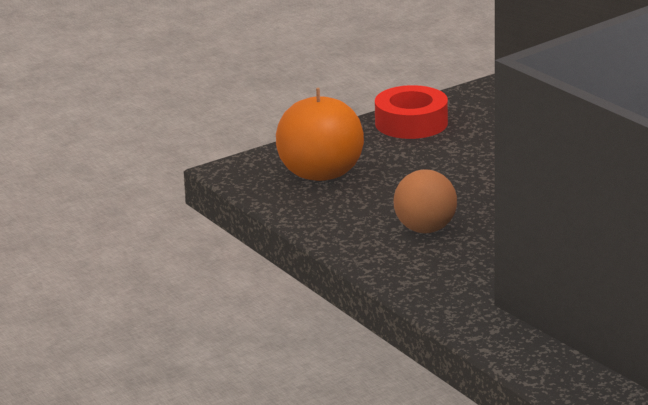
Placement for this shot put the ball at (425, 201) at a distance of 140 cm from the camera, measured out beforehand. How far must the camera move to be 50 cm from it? 90 cm
